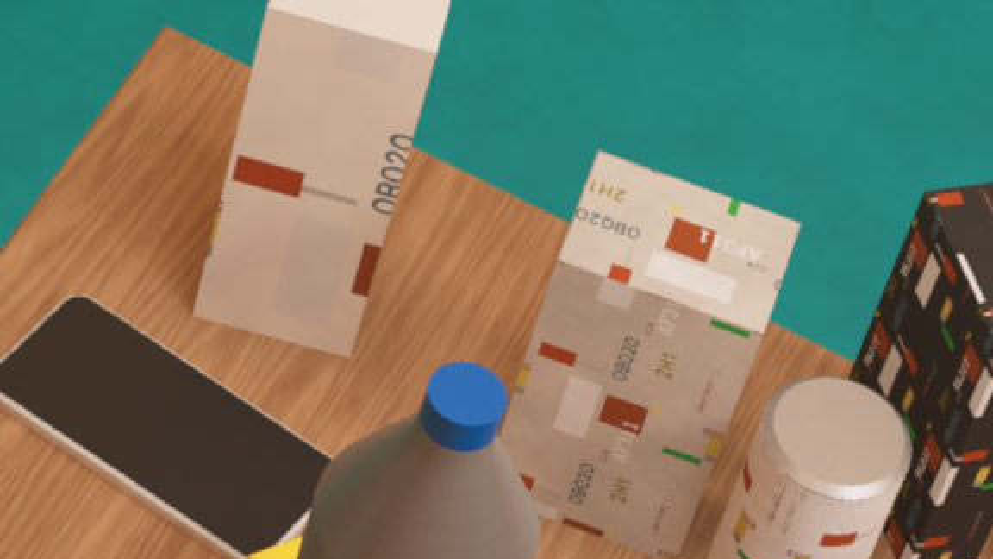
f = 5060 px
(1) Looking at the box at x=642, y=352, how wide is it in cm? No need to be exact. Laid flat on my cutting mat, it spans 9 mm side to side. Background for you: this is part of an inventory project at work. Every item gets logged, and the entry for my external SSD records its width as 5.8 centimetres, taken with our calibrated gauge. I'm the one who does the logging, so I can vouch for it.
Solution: Roughly 9 centimetres. The 9 mm figure must have the wrong number or unit.
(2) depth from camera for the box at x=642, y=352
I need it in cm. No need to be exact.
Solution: Roughly 215 centimetres.
